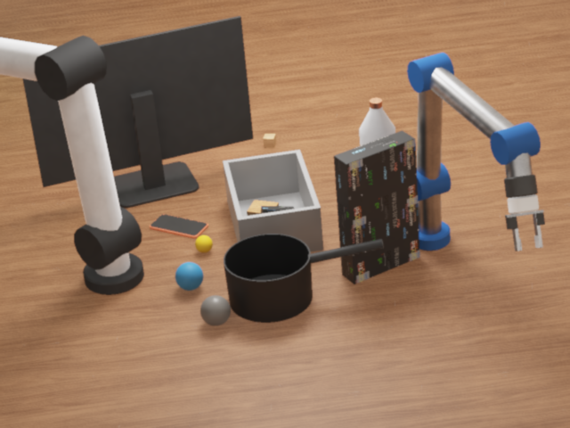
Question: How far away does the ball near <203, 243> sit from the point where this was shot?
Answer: ~3.6 m

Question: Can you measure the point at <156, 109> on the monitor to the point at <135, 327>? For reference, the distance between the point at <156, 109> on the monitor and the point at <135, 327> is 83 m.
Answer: About 0.7 m, going by the photo. Is 83 m a typo?

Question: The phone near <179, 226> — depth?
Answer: ~3.7 m

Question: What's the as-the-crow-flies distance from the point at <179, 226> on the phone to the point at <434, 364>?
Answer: ~0.9 m

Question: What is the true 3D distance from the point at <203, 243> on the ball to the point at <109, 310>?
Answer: ~0.3 m

